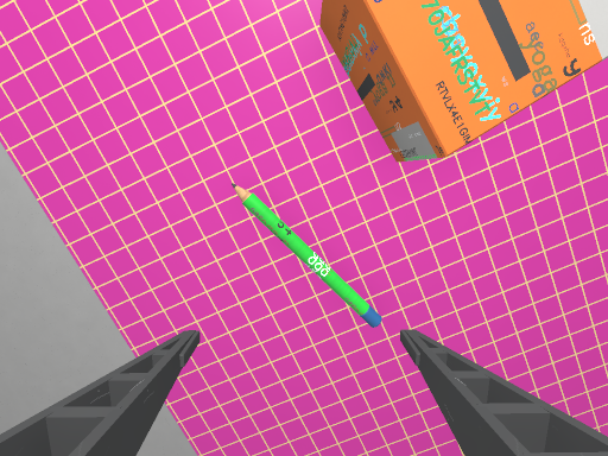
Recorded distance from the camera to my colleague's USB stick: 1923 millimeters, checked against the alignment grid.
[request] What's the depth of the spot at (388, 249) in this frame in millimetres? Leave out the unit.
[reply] 214
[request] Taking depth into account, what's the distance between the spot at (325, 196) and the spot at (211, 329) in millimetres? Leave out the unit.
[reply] 135
